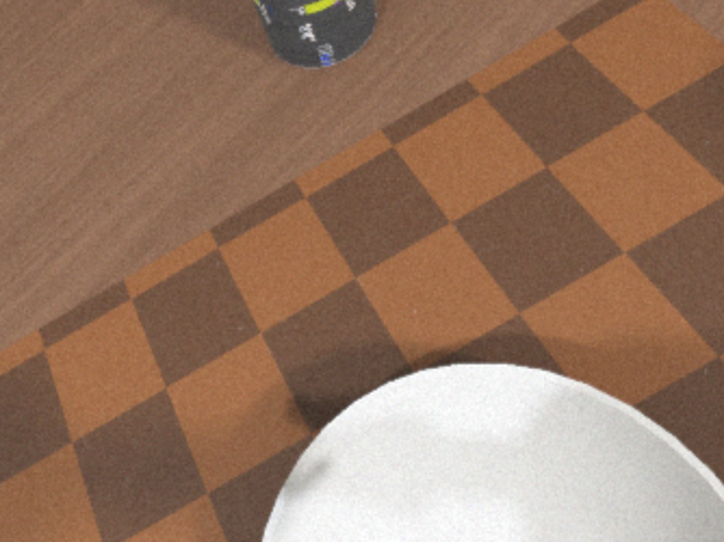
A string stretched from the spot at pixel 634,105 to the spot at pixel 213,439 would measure 258 mm.
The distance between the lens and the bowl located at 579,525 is 273 mm.
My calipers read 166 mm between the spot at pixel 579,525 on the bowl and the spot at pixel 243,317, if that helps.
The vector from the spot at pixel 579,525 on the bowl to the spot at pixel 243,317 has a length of 166 mm.
